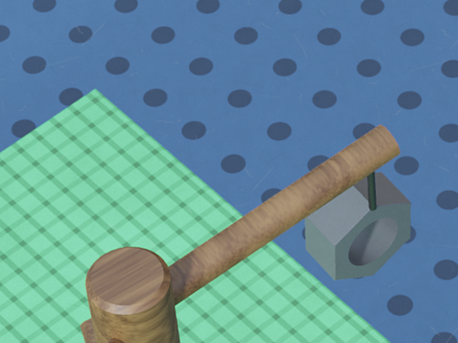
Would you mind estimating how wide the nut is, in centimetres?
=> around 3.7 centimeters
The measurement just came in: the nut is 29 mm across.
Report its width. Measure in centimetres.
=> 2.9 centimeters
